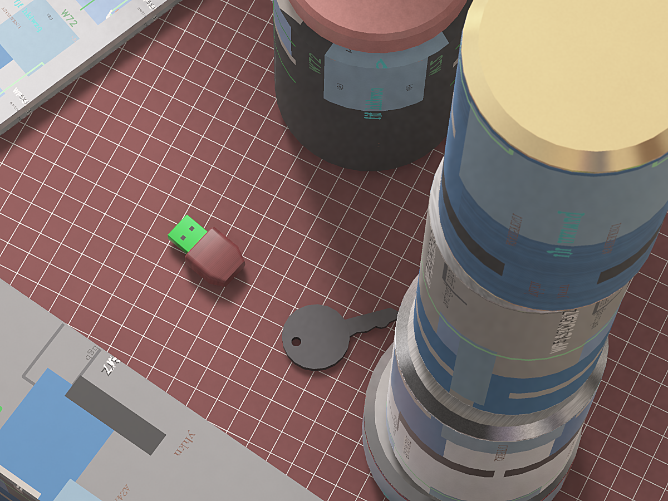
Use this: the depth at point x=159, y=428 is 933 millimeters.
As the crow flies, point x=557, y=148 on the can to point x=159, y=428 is 339 millimeters.
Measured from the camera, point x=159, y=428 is 933 millimeters away.
